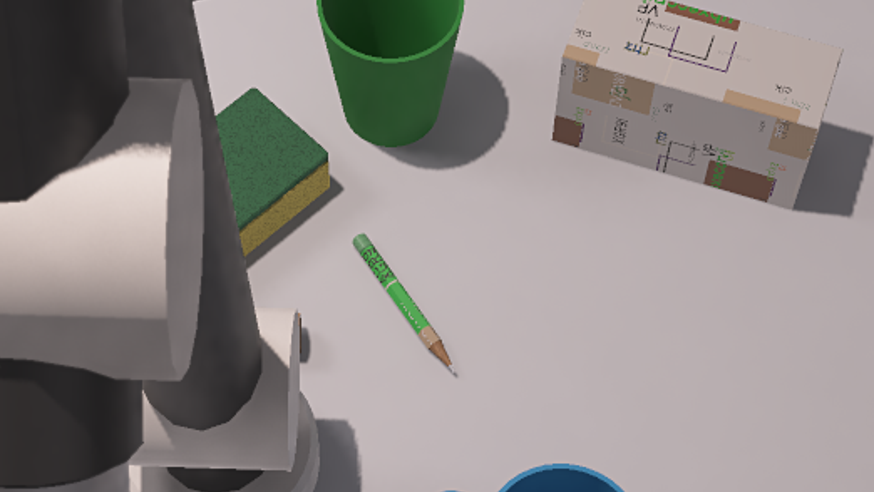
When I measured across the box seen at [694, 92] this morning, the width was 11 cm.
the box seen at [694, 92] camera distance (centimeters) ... 122
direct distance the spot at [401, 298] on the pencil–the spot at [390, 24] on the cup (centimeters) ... 19
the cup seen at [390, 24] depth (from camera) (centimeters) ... 130
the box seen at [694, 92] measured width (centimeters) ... 11
